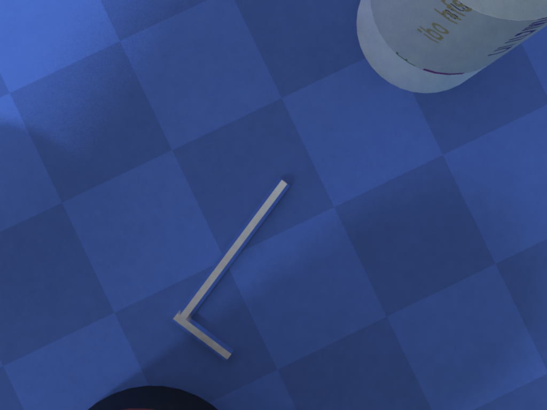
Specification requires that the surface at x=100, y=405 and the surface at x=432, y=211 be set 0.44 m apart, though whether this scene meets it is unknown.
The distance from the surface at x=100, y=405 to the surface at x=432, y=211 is 0.158 m.
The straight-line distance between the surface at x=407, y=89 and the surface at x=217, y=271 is 0.112 m.
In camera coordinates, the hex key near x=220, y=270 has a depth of 0.307 m.
